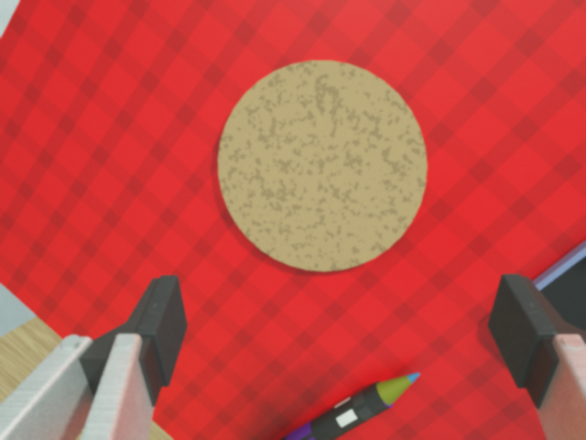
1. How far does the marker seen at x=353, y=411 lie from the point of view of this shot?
223 mm
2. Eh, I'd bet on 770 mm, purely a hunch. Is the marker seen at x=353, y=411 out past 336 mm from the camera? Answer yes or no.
No
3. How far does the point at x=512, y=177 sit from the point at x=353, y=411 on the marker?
134 mm
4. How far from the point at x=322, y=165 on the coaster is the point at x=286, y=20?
66 mm
